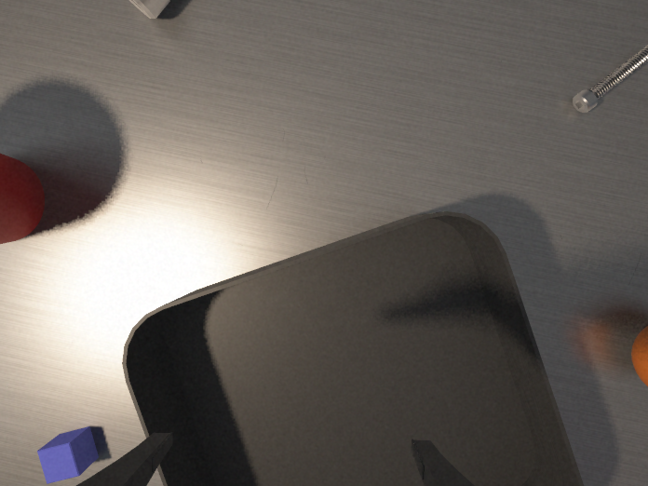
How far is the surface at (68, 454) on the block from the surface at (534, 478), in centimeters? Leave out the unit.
29
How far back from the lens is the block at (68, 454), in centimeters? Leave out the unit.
25.2
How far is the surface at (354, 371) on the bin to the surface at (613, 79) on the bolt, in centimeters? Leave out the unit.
23.7
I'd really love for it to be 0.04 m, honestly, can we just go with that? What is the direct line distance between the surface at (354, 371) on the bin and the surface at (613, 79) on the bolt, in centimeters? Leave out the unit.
23.7
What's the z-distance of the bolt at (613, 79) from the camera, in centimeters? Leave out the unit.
24.6
